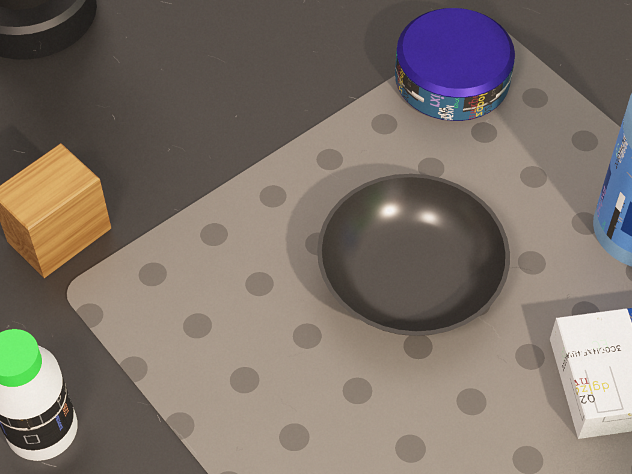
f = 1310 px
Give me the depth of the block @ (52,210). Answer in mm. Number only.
836

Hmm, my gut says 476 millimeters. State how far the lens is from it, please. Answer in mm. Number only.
836

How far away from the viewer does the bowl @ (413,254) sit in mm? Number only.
880

